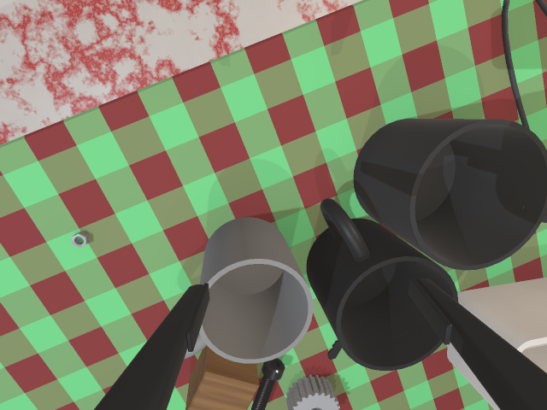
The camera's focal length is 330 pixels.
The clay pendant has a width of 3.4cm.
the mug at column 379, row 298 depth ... 28.4cm
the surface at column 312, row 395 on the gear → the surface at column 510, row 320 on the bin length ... 17cm
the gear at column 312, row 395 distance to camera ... 28.7cm
